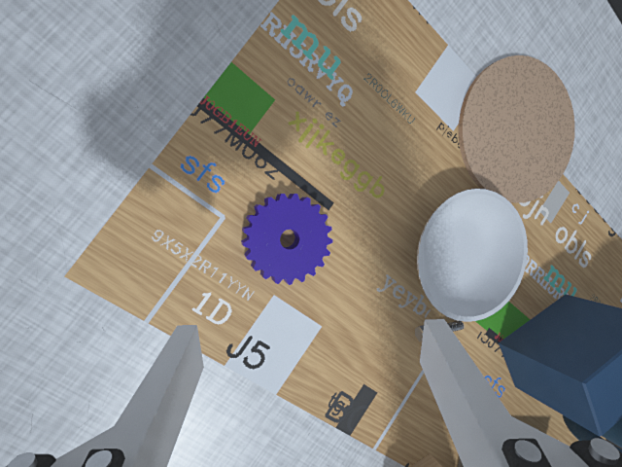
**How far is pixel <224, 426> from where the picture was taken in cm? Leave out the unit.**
20

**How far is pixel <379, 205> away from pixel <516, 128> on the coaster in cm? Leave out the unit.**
11.1

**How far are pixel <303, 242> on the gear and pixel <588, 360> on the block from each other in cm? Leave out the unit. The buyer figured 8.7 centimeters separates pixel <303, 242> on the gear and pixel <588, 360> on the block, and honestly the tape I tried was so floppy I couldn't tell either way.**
18

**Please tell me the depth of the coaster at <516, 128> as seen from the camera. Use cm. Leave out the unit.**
23.8

